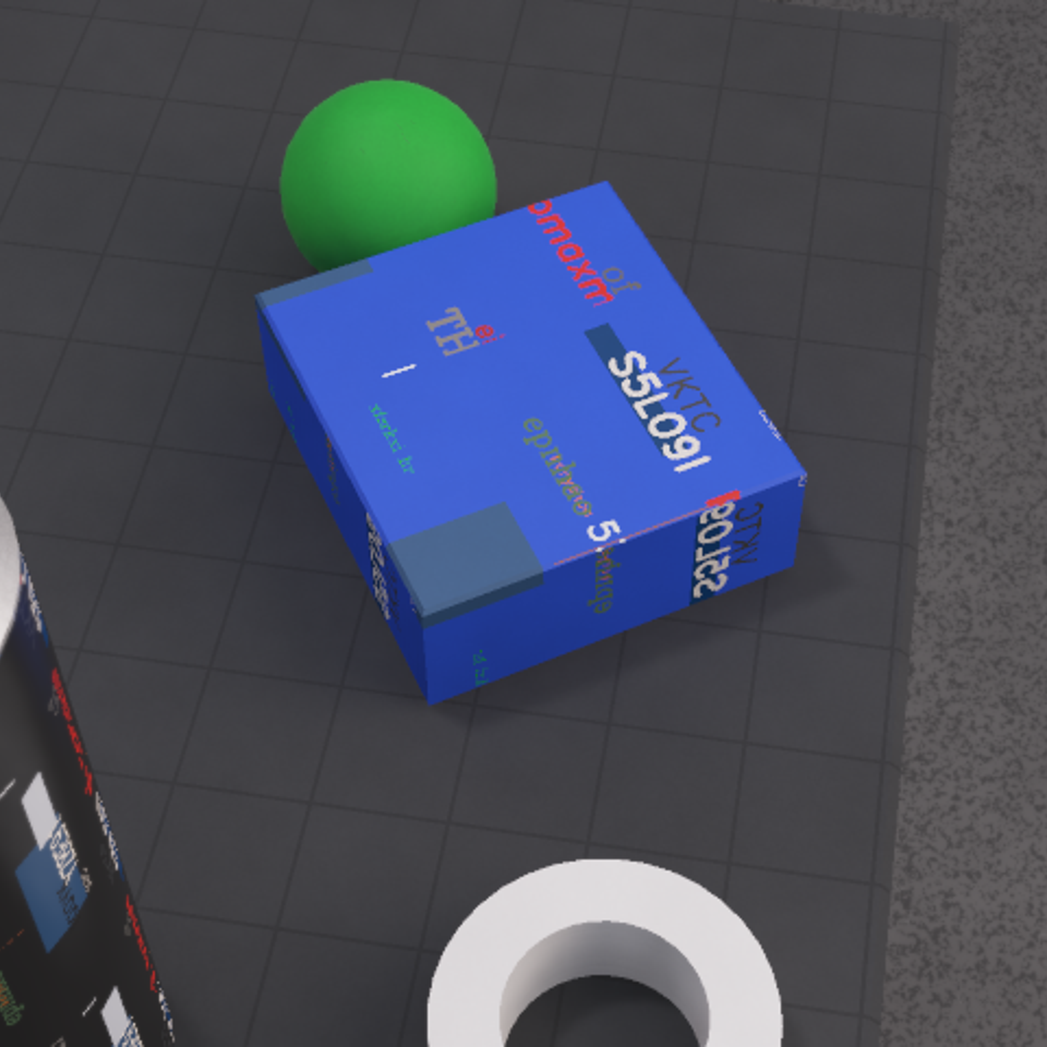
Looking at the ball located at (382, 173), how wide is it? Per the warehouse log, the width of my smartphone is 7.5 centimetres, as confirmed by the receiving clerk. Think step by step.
Distance ≈ 42.6 cm
Endpoints: (282, 197), (479, 133)
Span in the image = √((479 − 282)² + (197 − 133)²) = 207 px
Focal length ≈ 2200 px
Actual span = distance × span in the image ÷ focal length = 42.6 × 207 ÷ 2200 = 4.0 cm
